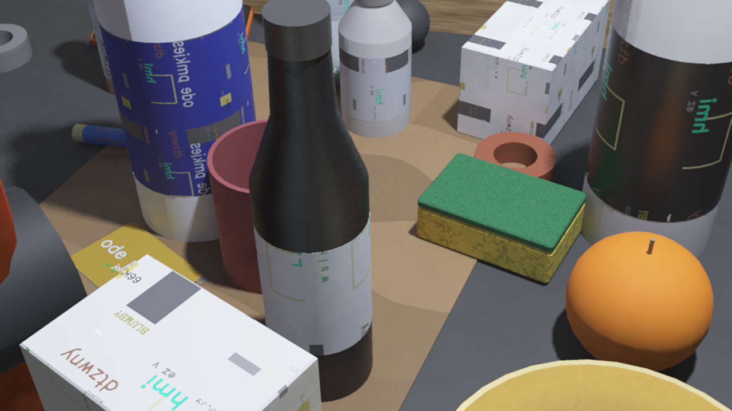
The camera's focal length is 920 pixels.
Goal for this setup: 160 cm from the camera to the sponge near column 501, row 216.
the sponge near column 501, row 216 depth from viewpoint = 59.3 cm.
